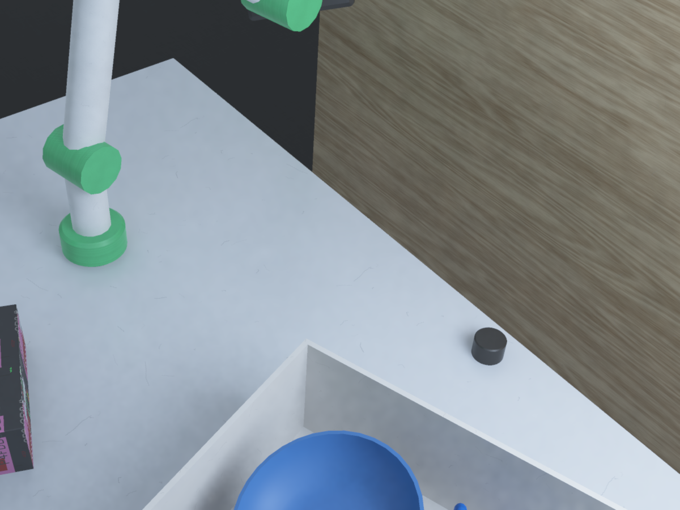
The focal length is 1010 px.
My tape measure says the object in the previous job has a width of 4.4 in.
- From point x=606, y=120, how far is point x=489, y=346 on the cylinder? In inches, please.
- 14.2 in.
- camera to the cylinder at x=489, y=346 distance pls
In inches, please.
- 40.5 in.
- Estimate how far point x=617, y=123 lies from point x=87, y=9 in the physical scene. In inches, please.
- 24.7 in.
